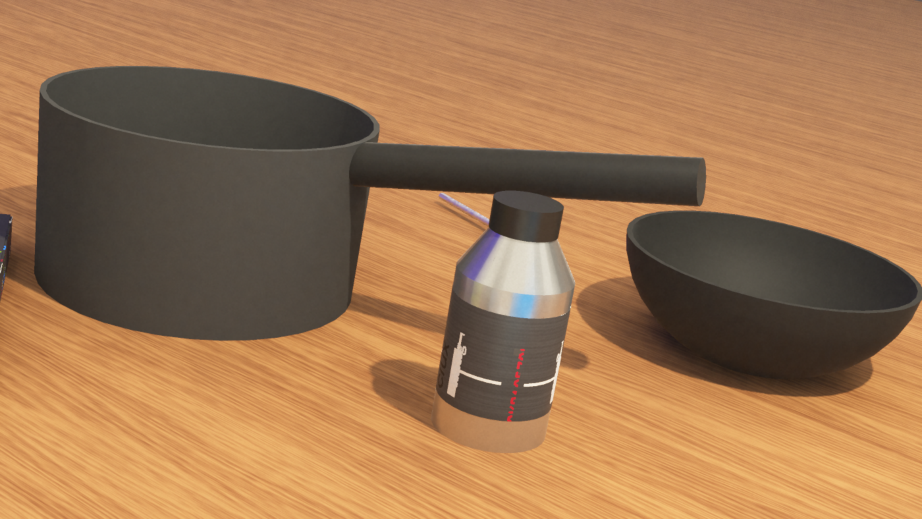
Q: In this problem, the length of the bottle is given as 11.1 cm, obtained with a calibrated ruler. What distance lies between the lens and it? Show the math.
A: True size ≈ 11.1 cm (from the question)
Endpoints: (482, 450), (530, 193)
Apparent size = √((530 − 482)² + (450 − 193)²) = 261 px
Focal length ≈ 1320 px
Distance = focal length × true size / apparent size = 1320 × 11.1 / 261 = 56.1 cm
